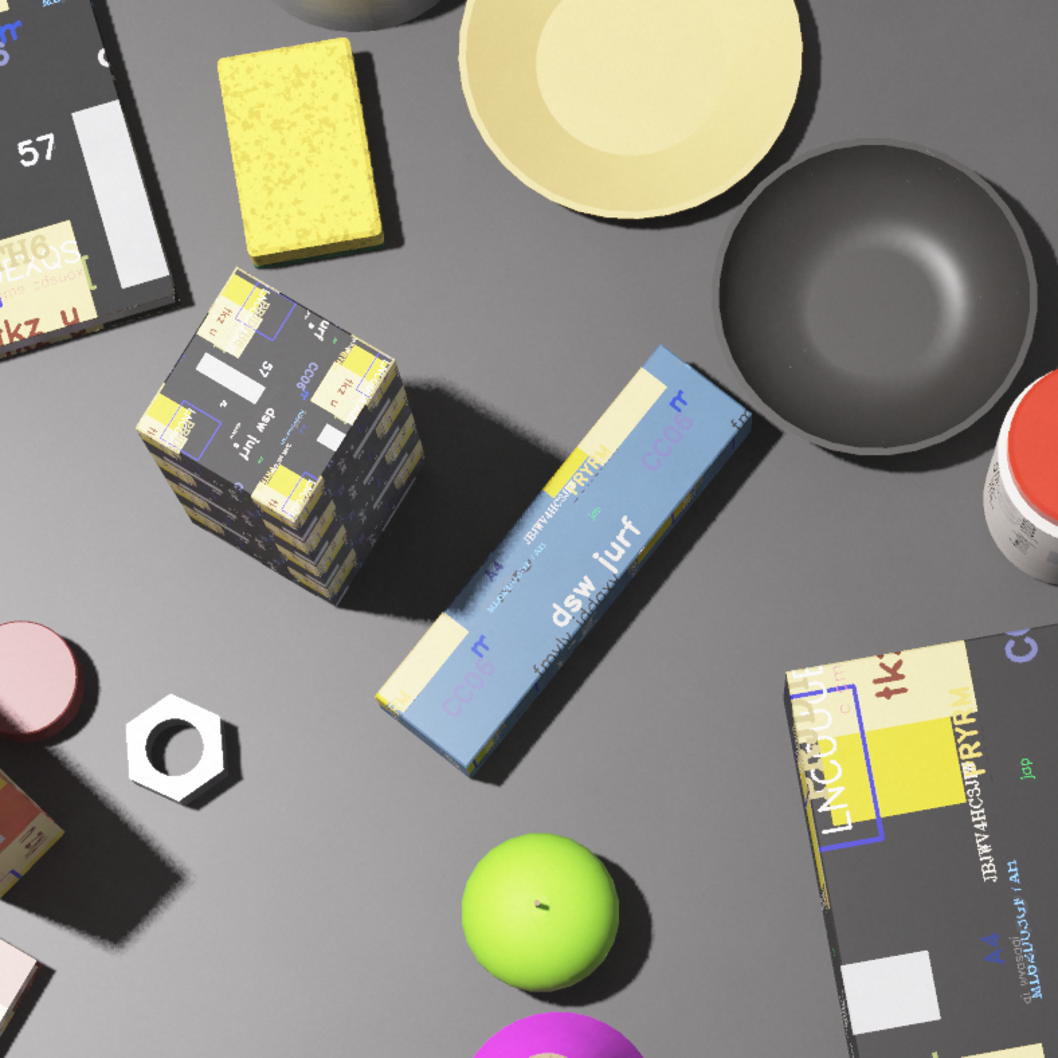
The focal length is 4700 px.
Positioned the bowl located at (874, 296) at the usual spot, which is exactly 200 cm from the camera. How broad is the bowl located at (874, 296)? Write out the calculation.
Distance from the camera = 200.0 cm, as given
Edges: (712, 296), (1035, 296)
Span in the image = 1035 - 712 = 323 px
True span = distance from the camera * span in the image / focal length = 200.0 * 323 / 4700 = 13.7 cm
